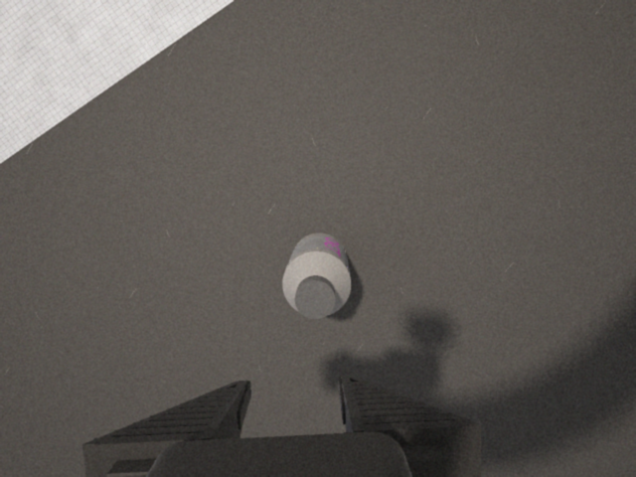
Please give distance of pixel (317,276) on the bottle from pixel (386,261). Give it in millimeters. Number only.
128
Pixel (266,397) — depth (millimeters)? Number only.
447
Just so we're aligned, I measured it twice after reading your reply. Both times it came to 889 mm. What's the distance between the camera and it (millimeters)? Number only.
889
